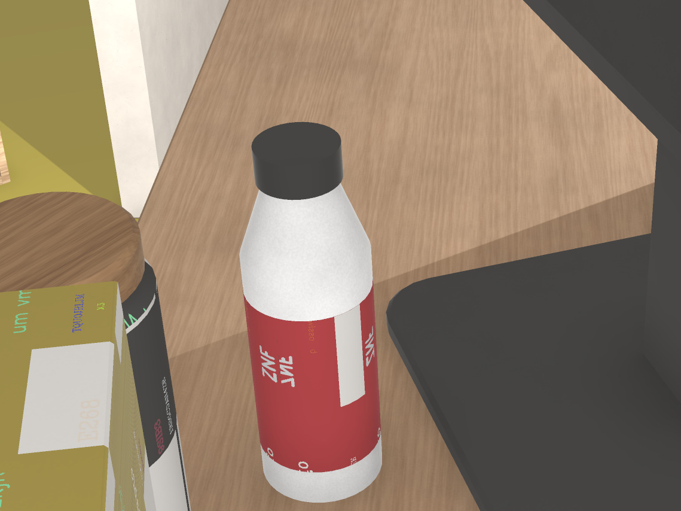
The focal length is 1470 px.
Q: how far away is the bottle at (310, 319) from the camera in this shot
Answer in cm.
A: roughly 50 centimetres
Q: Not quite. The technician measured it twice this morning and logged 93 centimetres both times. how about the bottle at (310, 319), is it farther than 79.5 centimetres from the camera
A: yep
